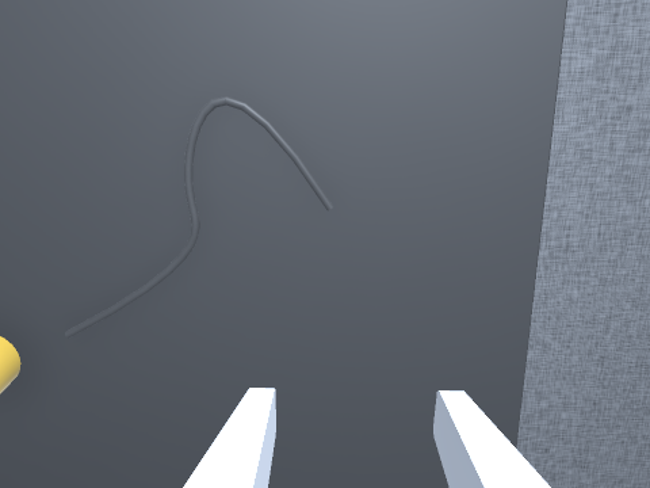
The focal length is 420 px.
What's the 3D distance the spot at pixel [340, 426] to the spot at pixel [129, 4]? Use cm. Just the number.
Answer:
36.2
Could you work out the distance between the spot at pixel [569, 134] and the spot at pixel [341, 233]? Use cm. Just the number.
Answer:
98.5
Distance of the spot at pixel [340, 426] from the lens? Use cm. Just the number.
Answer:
36.8
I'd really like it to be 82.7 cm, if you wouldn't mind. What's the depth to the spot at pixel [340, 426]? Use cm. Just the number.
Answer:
36.8
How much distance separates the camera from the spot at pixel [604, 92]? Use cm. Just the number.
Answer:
102.3
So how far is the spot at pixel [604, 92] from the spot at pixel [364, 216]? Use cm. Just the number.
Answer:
102.7
